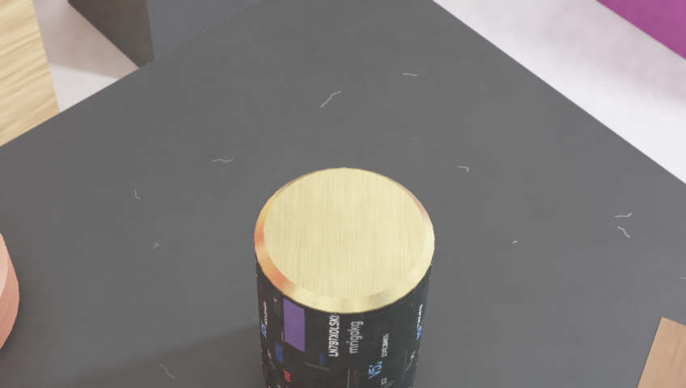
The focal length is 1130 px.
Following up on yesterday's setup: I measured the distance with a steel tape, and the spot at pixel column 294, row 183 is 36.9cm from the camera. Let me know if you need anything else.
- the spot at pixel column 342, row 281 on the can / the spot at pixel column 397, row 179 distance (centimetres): 14.3
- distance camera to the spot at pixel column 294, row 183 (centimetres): 36.9
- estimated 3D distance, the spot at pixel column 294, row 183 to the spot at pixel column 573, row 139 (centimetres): 17.7
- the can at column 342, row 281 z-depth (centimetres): 34.5
